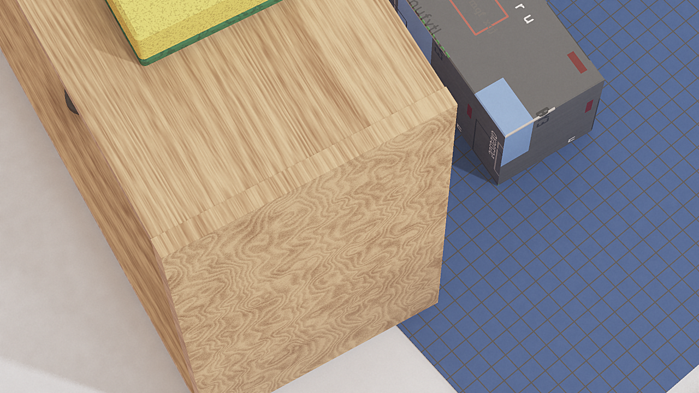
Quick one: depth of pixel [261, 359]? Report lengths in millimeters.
~1083 millimetres
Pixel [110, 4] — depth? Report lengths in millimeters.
~916 millimetres
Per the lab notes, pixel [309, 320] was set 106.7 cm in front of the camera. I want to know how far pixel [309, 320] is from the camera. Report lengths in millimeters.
1067 millimetres
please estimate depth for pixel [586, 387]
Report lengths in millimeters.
~1144 millimetres
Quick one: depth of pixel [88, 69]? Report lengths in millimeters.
~917 millimetres
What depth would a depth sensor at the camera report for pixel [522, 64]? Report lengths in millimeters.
~1144 millimetres
